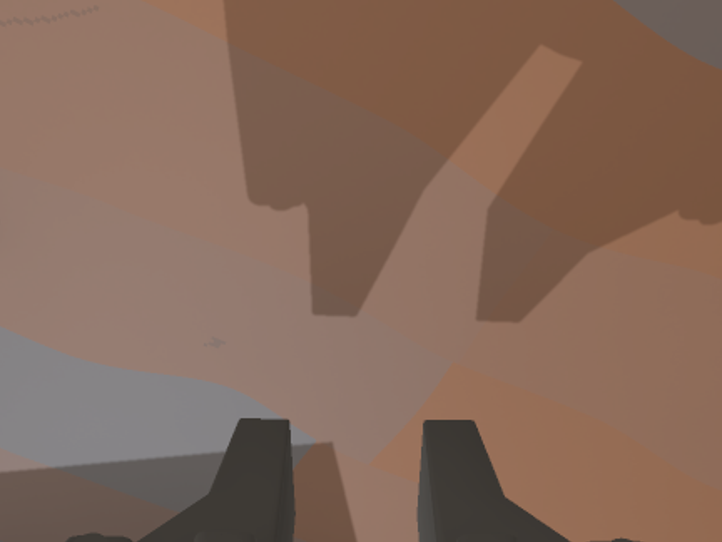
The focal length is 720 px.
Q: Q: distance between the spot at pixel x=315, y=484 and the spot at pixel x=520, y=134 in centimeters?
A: 7.9 centimetres
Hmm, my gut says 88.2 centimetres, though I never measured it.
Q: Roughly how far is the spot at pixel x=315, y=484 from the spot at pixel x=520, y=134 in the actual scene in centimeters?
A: 7.9 centimetres
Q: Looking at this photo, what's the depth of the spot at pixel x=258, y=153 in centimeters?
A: 10.3 centimetres
